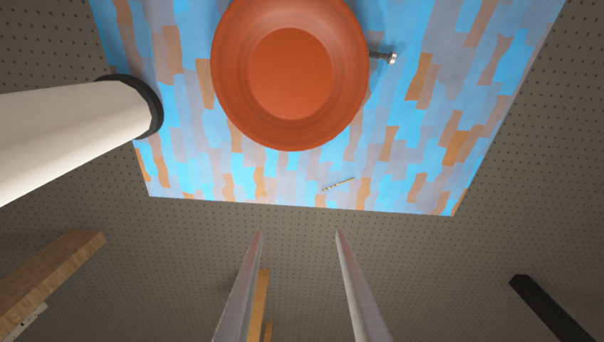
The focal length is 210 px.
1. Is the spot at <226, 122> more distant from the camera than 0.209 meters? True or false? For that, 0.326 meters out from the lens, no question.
True
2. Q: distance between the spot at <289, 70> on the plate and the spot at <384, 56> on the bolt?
Approximately 0.123 meters
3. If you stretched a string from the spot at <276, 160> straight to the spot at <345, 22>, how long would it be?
Approximately 0.21 meters
